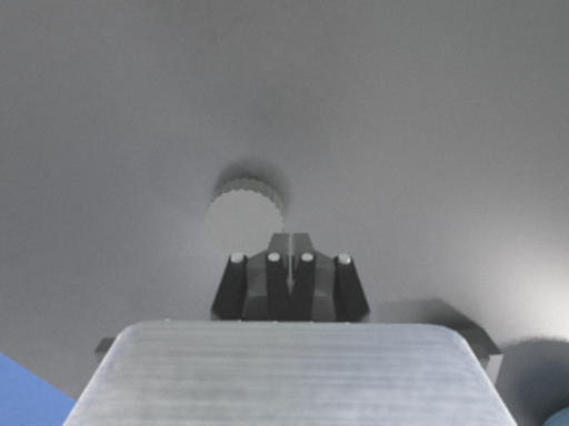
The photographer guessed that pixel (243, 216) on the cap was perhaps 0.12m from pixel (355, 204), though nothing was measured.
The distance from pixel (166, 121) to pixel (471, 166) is 0.22m.
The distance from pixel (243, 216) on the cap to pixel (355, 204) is 0.09m.
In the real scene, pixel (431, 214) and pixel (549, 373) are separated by 0.25m, point to point.
